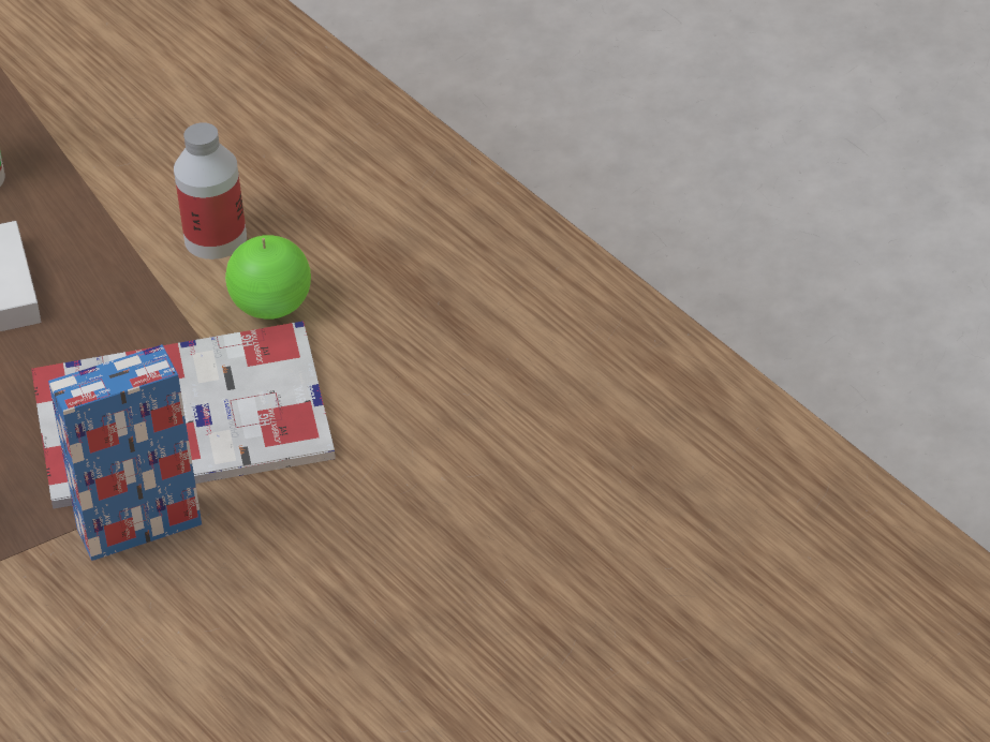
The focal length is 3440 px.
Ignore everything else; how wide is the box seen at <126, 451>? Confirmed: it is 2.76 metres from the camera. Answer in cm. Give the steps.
Distance = 276.0 cm (your figure)
Endpoints: (64, 464), (187, 440)
Size in pixels = √((187 − 64)² + (464 − 440)²) = 125 px
True size = distance × size in pixels ÷ focal length = 276.0 × 125 ÷ 3440 = 10.0 cm
